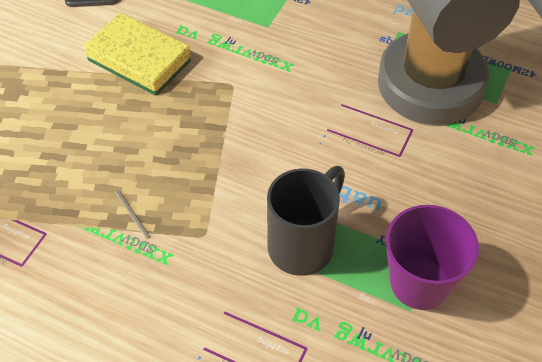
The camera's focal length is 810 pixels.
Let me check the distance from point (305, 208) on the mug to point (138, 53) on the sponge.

about 0.292 m

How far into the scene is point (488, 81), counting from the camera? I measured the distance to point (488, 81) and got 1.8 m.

1.8 m

